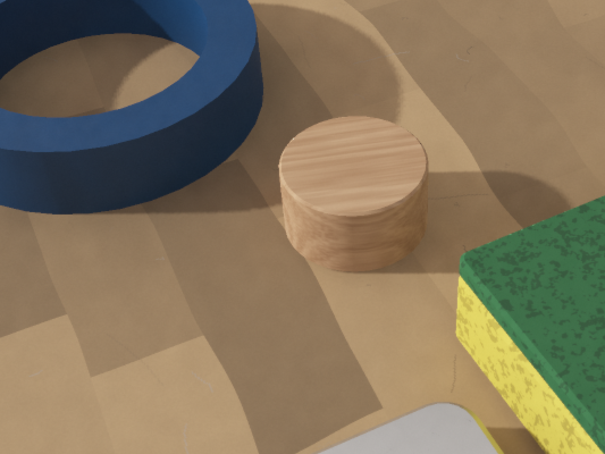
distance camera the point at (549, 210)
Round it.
32 centimetres

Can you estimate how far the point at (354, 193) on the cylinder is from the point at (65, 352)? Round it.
9 centimetres

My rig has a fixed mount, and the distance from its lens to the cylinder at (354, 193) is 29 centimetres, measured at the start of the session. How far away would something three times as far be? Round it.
87 centimetres

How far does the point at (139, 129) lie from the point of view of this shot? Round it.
31 centimetres

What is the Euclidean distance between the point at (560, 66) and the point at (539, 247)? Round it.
12 centimetres

